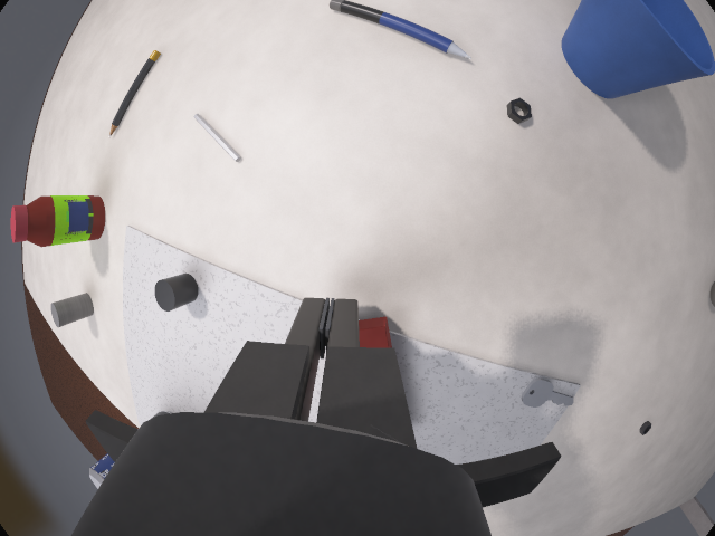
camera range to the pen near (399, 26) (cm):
11.5
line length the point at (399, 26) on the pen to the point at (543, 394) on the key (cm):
24.7
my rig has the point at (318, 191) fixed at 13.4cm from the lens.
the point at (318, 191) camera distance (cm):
13.4
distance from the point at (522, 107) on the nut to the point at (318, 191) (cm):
11.8
